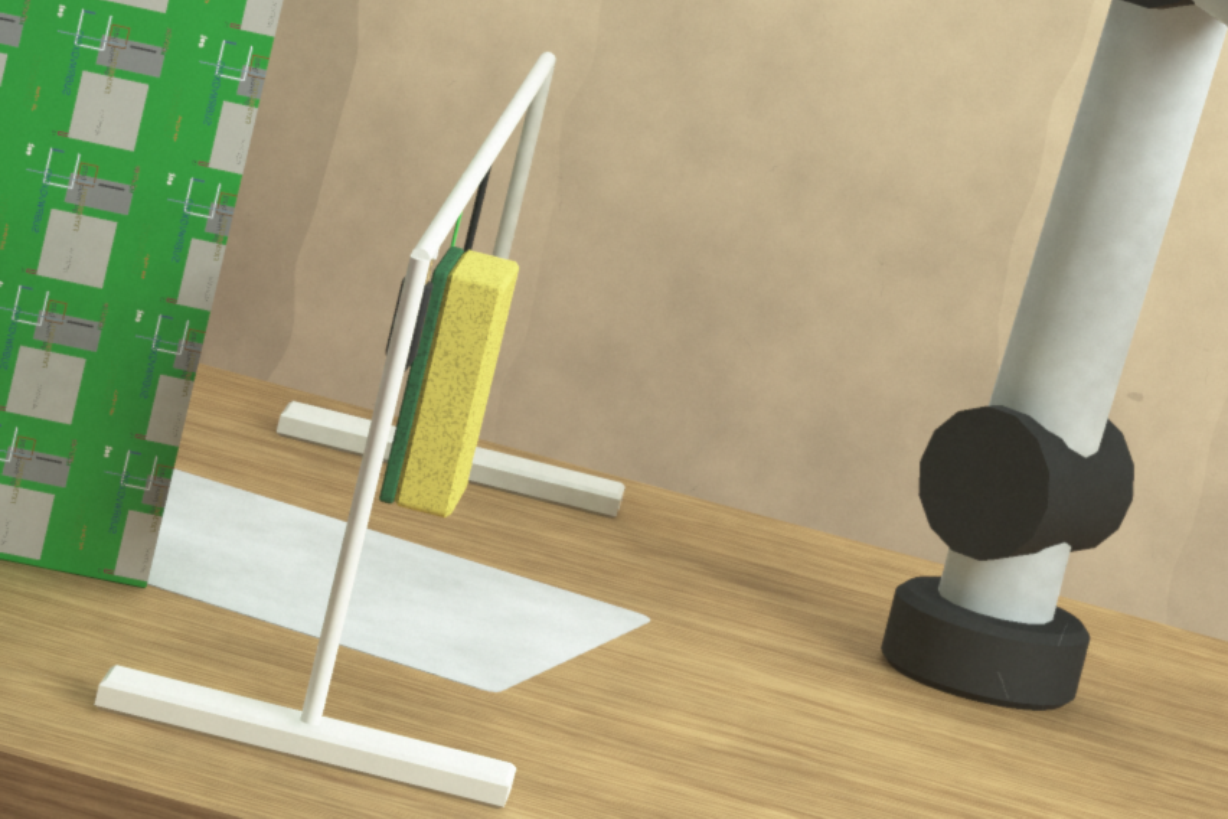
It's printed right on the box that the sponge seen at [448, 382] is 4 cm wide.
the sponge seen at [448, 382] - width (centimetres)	4
